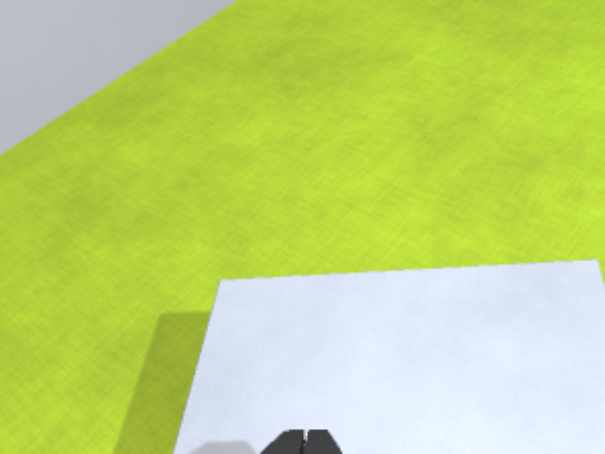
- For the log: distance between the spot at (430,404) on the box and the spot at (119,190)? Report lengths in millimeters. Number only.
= 239
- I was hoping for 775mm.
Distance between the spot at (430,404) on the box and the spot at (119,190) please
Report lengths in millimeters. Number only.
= 239
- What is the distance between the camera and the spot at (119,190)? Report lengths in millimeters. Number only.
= 365
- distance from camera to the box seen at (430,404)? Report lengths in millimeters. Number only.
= 186
